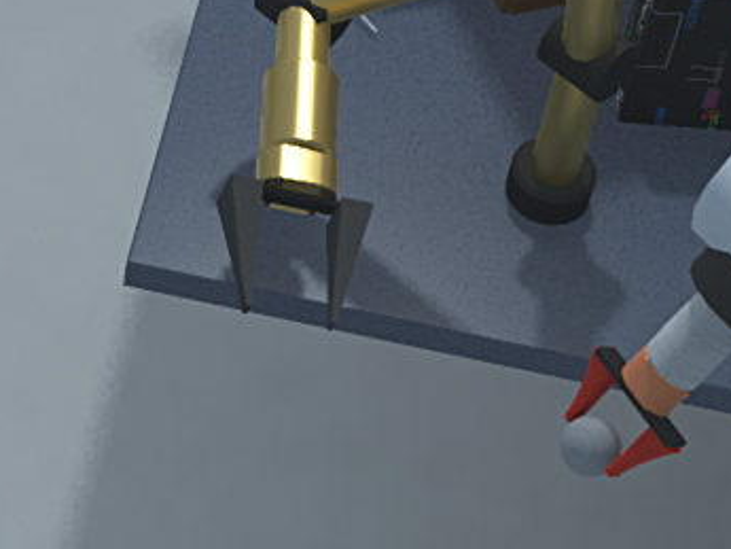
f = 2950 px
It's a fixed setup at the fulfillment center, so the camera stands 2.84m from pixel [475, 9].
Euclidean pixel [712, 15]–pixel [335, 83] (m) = 0.38
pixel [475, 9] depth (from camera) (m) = 2.84
